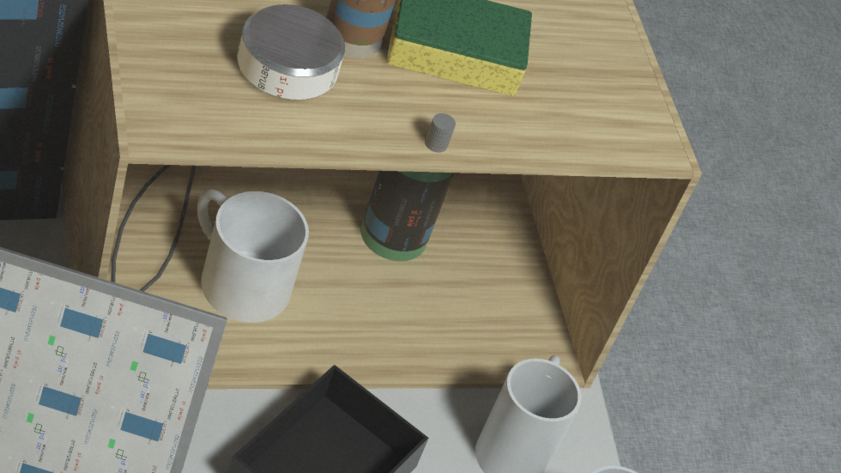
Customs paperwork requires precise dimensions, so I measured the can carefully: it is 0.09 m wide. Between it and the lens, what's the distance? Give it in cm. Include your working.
Actual size ≈ 9.0 cm, as given
Edges: (241, 37), (340, 66)
Size in the image = √((340 - 241)² + (66 - 37)²) = 103 px
Focal length ≈ 1780 px
Depth = focal length · actual size / size in the image = 1780 · 9.0 / 103 = 155.5 cm
